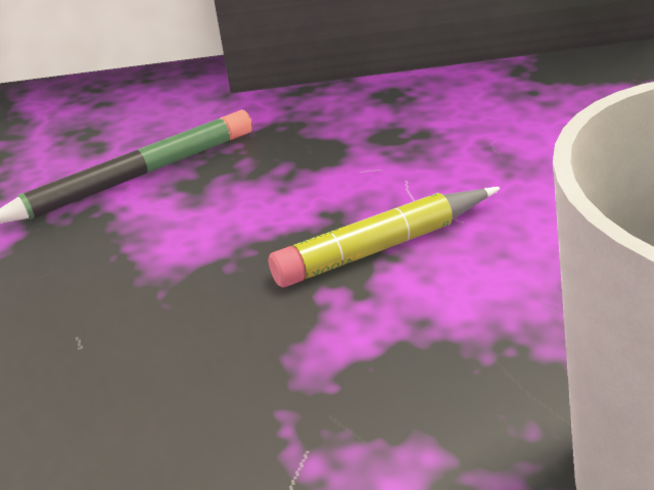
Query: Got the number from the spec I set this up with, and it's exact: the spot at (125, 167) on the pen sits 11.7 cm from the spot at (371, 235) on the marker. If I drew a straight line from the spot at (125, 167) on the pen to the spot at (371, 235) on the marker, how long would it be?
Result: 11.7 cm
